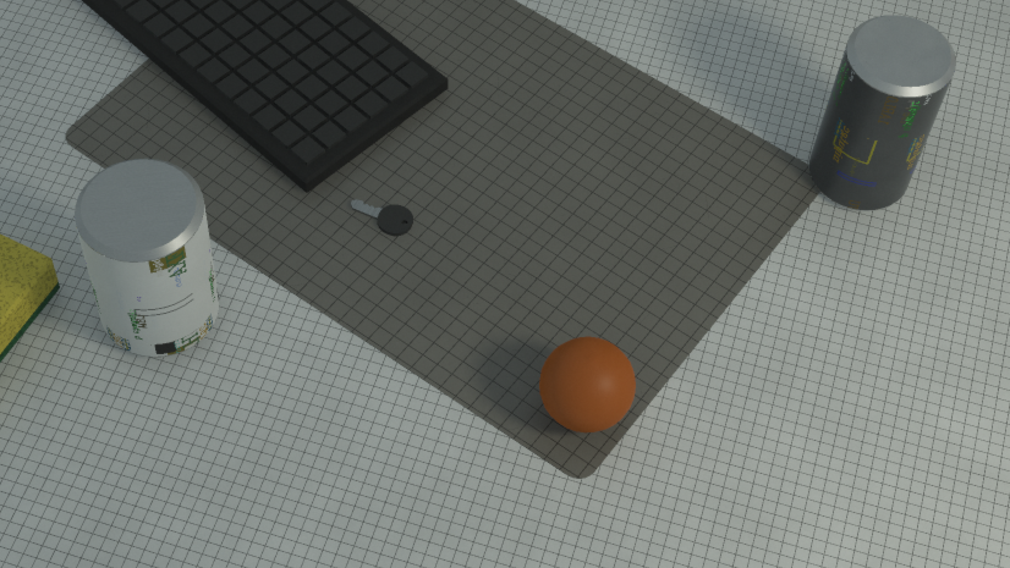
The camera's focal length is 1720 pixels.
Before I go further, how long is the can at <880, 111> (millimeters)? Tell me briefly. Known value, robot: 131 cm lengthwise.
That 131 cm doesn't fit this picture. I'd estimate 131mm.

